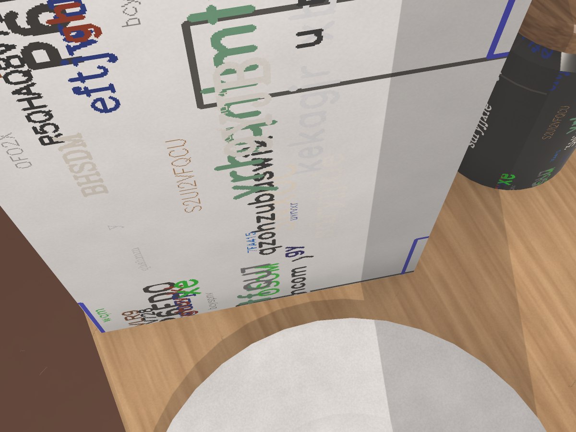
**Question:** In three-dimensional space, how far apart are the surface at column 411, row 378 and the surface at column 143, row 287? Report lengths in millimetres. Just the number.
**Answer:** 122

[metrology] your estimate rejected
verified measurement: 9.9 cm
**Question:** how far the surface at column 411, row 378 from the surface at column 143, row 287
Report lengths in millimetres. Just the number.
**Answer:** 99

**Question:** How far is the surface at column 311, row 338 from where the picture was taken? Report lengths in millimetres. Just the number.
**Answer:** 254

